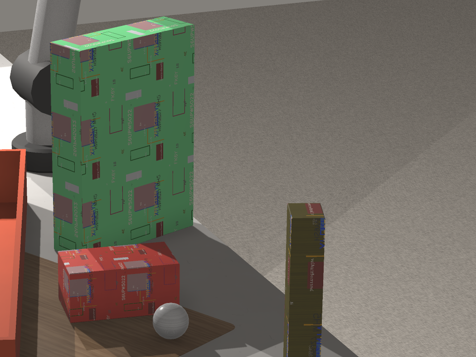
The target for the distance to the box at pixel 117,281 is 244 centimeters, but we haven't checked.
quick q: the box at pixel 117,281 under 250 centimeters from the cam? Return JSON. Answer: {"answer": true}
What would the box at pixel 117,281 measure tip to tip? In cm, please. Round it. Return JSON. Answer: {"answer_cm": 14}
